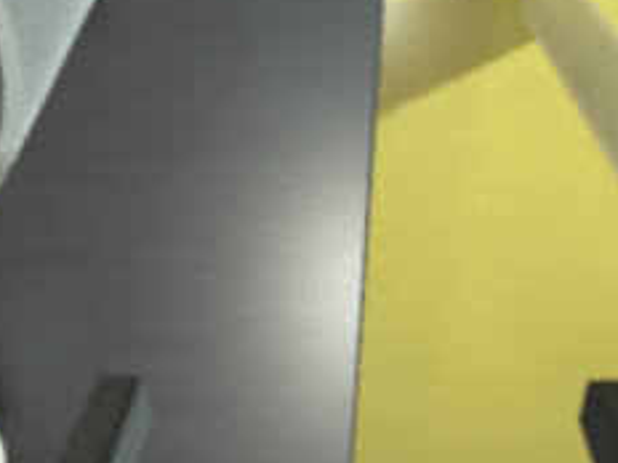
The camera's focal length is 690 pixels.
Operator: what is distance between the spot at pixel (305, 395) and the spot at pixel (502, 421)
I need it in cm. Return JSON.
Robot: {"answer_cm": 136.7}
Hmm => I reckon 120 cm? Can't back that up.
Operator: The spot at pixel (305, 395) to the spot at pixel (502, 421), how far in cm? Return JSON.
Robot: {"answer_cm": 136.7}
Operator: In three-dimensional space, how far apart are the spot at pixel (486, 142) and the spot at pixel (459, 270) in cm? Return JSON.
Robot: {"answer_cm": 28.1}
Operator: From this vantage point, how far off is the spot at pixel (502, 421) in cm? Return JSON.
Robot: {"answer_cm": 155.7}
